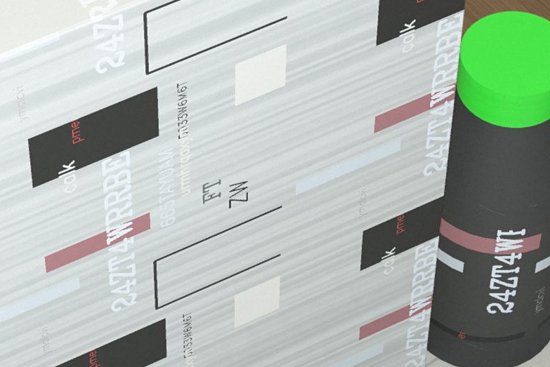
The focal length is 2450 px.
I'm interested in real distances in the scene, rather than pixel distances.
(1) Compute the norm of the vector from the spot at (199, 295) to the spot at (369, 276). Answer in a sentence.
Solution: In the real scene, the spot at (199, 295) and the spot at (369, 276) are separated by 5.7 cm, point to point.
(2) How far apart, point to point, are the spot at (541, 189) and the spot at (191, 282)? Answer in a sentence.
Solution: A string stretched from the spot at (541, 189) to the spot at (191, 282) would measure 11 cm.
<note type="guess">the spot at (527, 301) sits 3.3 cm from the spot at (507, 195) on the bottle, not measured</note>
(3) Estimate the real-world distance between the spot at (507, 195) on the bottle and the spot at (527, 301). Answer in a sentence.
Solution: The straight-line distance between the spot at (507, 195) on the bottle and the spot at (527, 301) is 5.1 cm.
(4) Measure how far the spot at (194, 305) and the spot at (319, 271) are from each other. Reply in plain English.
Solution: Straight-line distance, the spot at (194, 305) to the spot at (319, 271): 3.8 cm.
